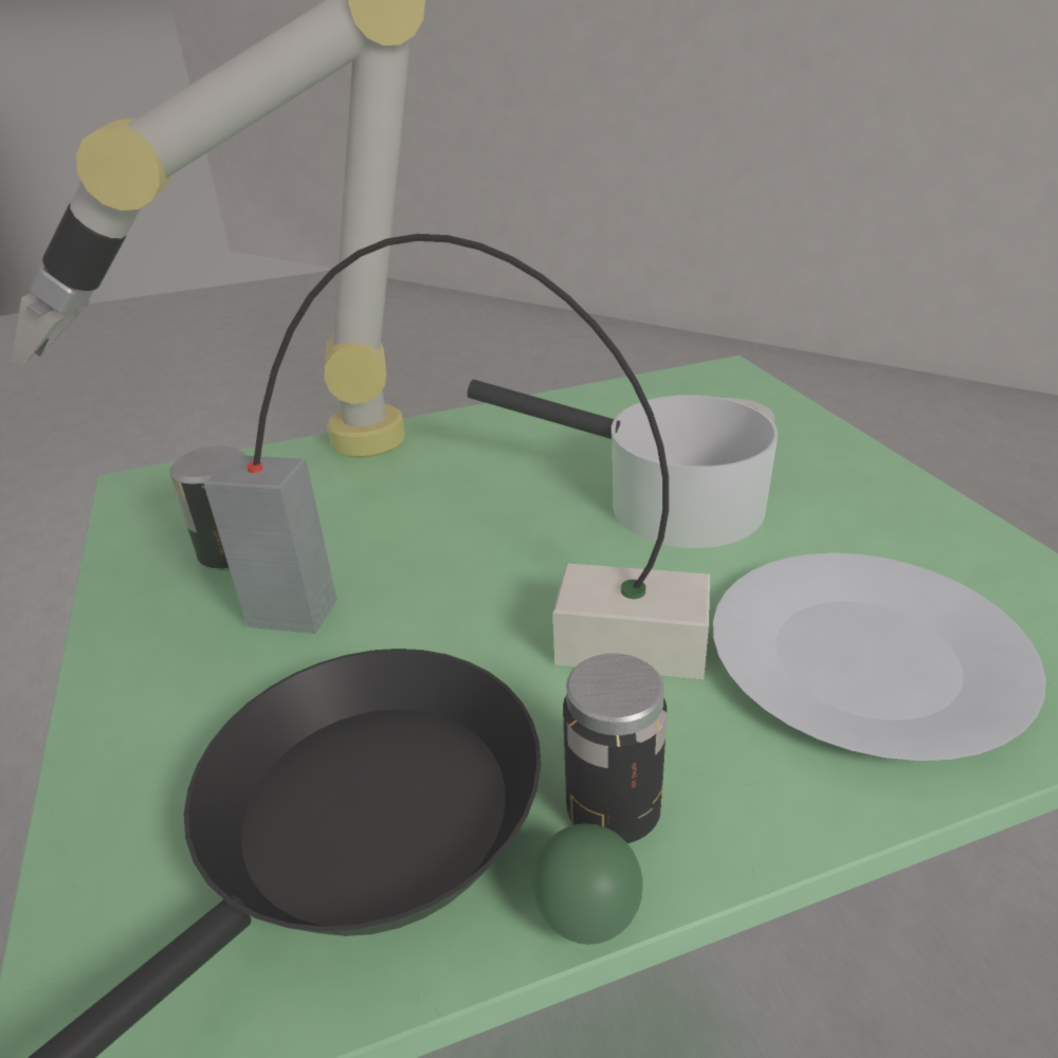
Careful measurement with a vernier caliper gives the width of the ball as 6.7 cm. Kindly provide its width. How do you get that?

Actual size ~ 6.7 cm (from the question)
There's nothing to calculate: the width is 6.7 cm.
